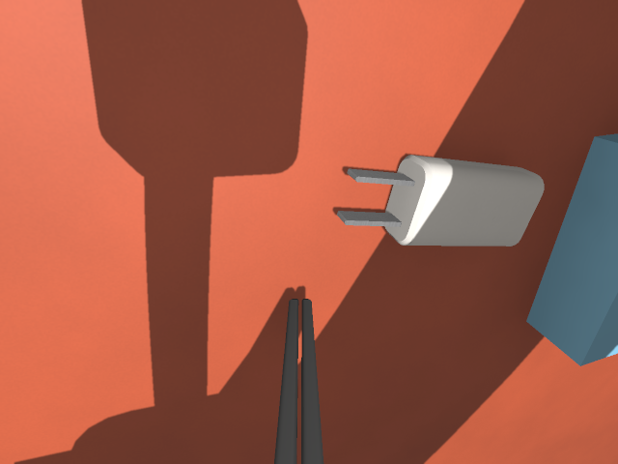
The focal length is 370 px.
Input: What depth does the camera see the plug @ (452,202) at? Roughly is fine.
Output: Approx. 11 cm
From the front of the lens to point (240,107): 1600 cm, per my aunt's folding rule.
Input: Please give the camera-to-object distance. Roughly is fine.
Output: Roughly 9 cm. The 1600 cm figure must have the wrong number or unit.
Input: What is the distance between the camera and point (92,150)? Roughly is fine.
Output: Approx. 8 cm
